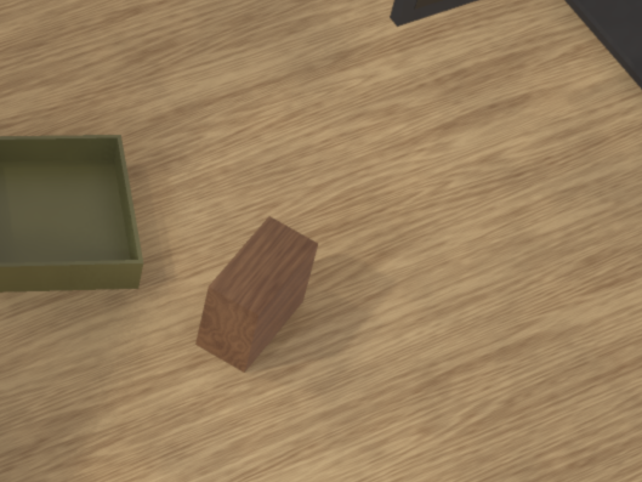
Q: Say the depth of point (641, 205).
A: Somewhere near 1.66 m.
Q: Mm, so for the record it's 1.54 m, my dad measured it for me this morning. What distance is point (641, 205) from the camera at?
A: Depth: 1.54 m.
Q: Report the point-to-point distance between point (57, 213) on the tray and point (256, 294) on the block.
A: I get 0.13 m.
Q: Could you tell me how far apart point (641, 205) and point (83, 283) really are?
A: Straight line: 0.32 m.
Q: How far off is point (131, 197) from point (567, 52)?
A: Straight line: 0.3 m.
